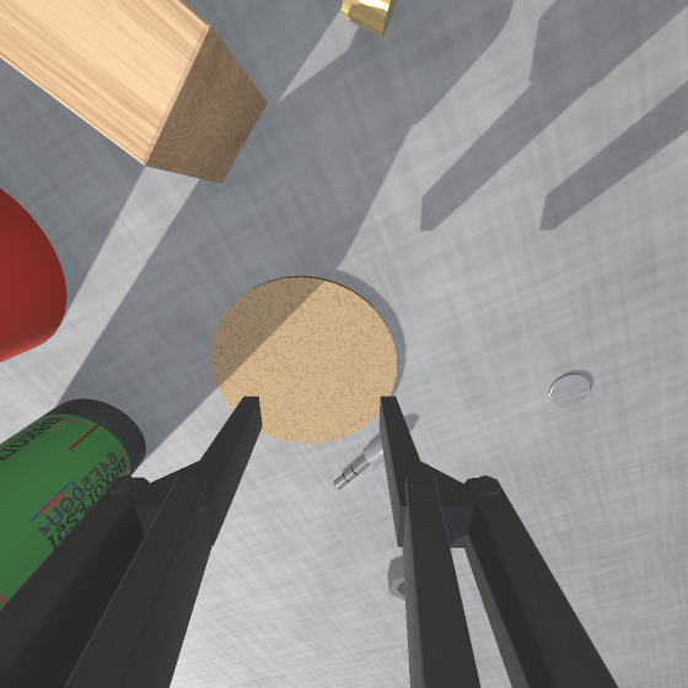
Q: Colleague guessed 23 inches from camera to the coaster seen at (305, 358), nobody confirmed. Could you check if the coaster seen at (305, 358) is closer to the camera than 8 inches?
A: Yes.
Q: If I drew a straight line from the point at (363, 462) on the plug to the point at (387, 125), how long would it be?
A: Roughly 7 inches.
